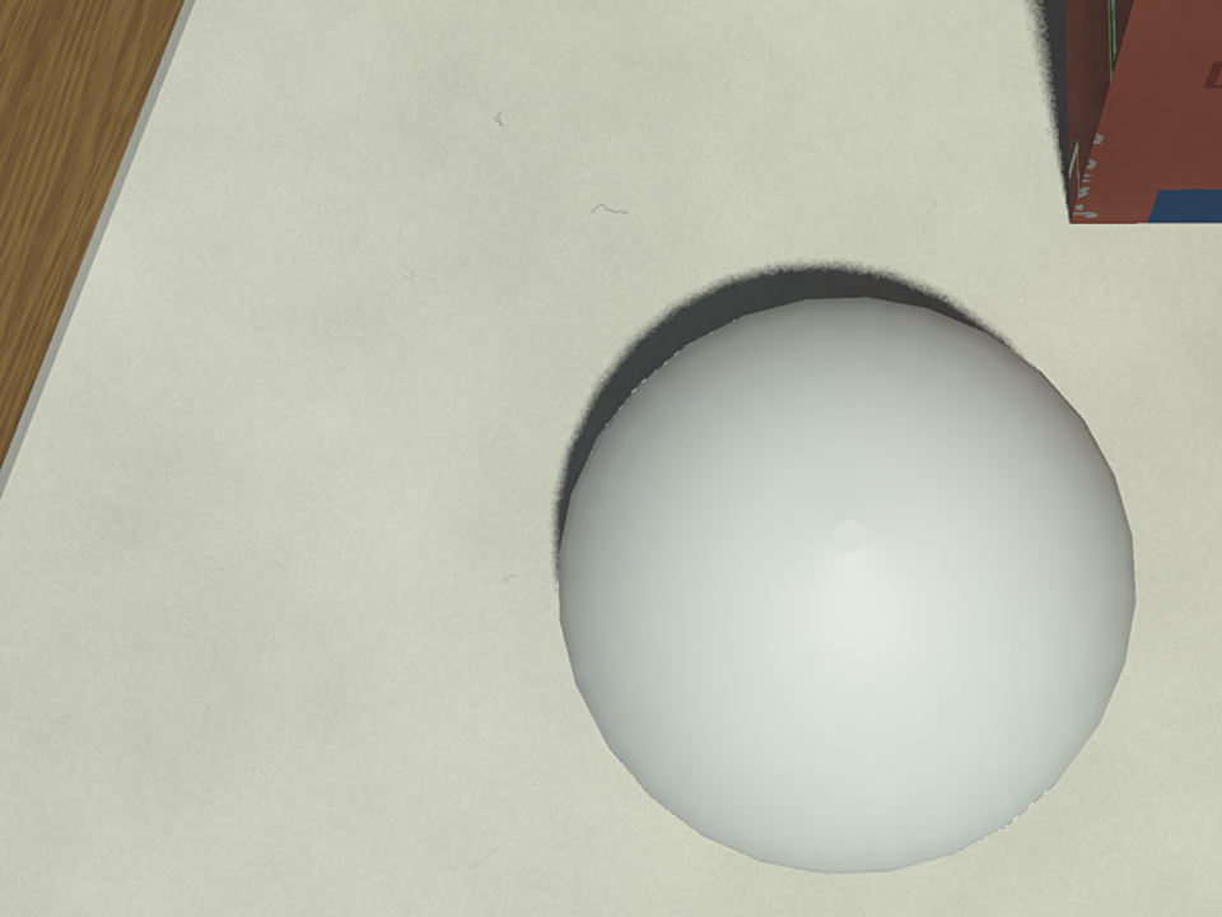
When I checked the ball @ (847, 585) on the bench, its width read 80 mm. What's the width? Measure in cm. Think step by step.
True size = 8.0 cm (given)
No estimate is needed, so the answer is 8.0 cm.
